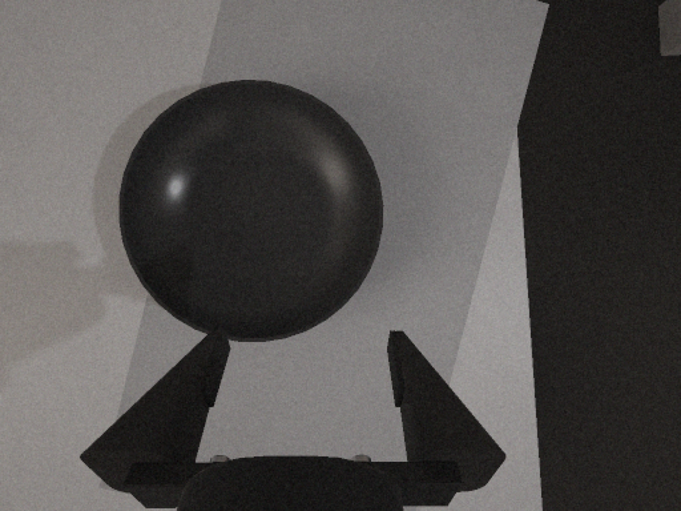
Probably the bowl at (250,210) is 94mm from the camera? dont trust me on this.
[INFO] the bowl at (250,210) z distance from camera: 279mm.
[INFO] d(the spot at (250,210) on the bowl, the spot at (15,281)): 198mm.
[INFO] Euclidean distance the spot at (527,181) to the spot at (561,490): 966mm.
